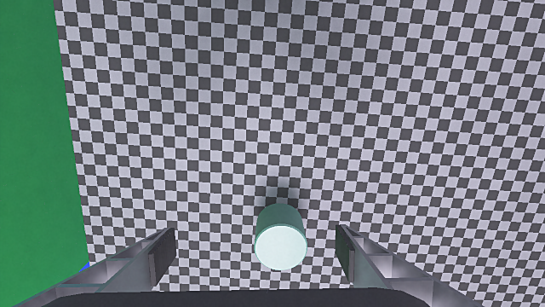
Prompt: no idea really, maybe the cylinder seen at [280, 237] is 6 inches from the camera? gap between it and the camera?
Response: 7.3 inches or so.

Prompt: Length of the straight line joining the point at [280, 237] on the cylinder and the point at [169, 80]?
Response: About 5.4 inches, straight-line.

